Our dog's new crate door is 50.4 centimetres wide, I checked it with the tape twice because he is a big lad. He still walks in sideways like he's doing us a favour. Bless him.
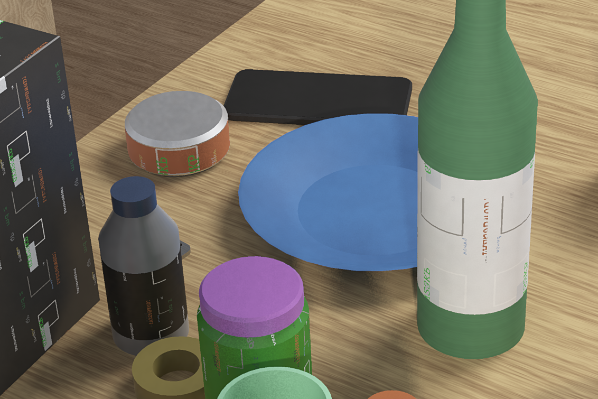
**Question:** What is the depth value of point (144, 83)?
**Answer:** It's about 269.8 centimetres away.

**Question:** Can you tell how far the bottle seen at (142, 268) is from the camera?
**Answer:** Roughly 103.3 centimetres from the viewpoint.

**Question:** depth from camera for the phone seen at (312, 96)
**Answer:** Roughly 133.3 centimetres.

